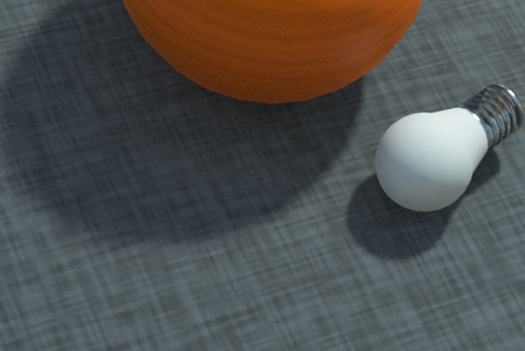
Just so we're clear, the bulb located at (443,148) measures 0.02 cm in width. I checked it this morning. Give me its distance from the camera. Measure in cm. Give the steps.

0.02 cm can't be right, so I'll go by the picture.
Real size ~ 2.0 cm
Edges: (415, 113), (476, 167)
Apparent size = sqrt((476 - 415)**2 + (167 - 113)**2) = 81 px
Focal length ~ 1920 px
Distance = focal length * real size / apparent size = 1920 * 2.0 / 81 = 47.4 cm
